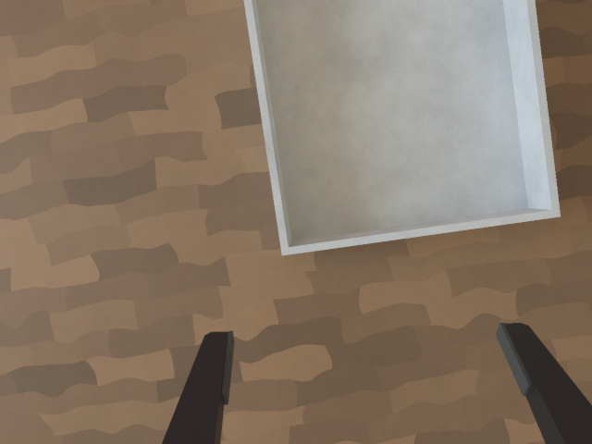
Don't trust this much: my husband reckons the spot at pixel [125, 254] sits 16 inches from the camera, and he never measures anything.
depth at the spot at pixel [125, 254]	13.6 inches
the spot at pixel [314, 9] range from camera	12.8 inches
